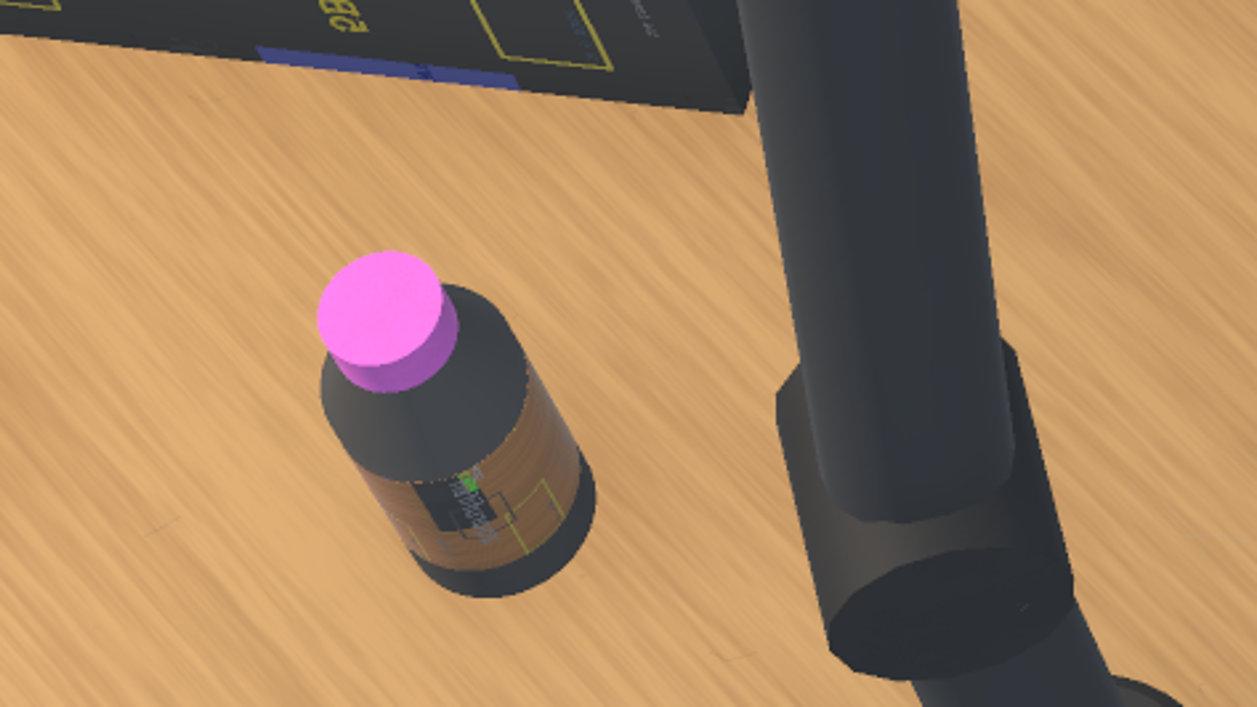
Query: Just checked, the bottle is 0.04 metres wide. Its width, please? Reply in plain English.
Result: You said it's 0.04 metres.
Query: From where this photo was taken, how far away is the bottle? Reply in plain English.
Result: 1.42 metres.
